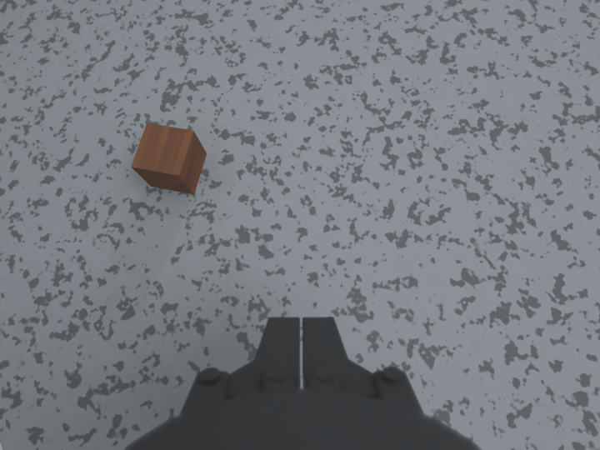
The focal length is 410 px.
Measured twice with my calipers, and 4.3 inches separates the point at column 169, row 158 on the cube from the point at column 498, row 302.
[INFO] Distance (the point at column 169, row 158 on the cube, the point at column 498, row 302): 4.3 inches
